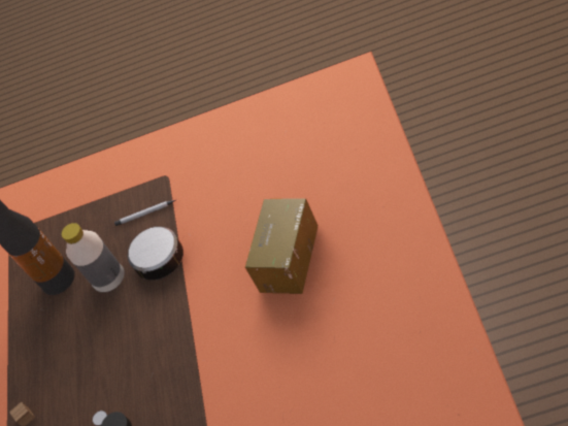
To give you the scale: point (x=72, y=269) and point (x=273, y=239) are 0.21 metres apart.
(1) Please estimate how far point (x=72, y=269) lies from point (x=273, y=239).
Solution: 0.21 metres
